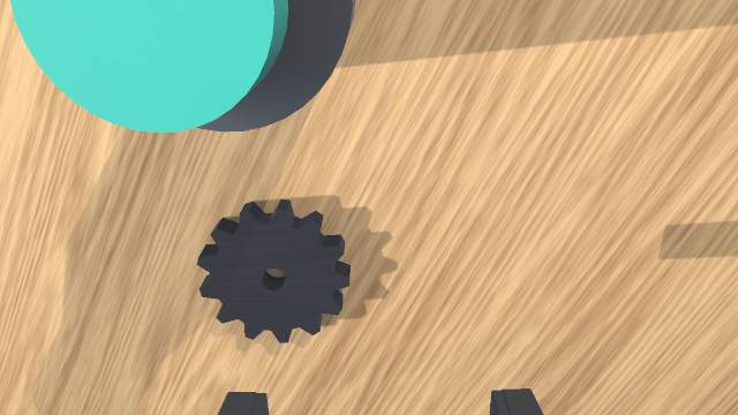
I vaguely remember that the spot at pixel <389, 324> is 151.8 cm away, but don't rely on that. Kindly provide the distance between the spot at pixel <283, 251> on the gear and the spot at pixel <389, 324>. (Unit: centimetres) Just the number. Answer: 5.3
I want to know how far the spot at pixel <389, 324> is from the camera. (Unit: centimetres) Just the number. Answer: 21
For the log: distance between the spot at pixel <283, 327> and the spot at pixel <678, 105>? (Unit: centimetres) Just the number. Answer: 15.6
